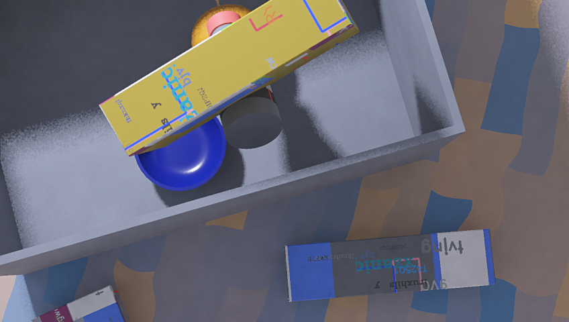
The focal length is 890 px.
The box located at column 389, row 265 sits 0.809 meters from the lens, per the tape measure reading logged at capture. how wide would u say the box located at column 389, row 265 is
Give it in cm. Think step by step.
Distance ≈ 80.9 cm (given)
Endpoints: (387, 237), (392, 292)
Apparent size = √((392 - 387)² + (292 - 237)²) = 55 px
Real size = distance · apparent size / focal length = 80.9 · 55 / 890 = 5.0 cm
